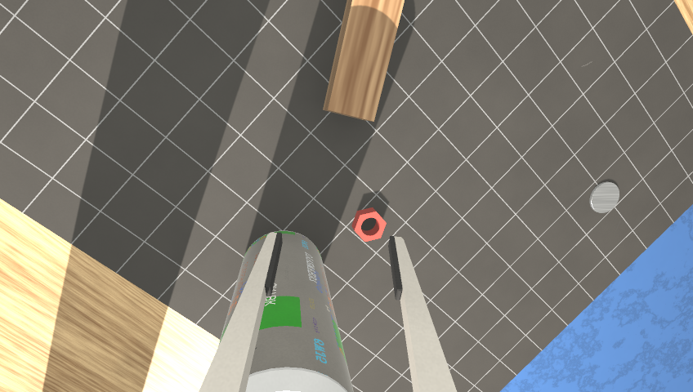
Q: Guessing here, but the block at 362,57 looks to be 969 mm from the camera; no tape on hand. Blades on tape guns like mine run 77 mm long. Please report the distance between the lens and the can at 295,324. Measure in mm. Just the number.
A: 128
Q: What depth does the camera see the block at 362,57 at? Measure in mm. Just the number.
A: 186
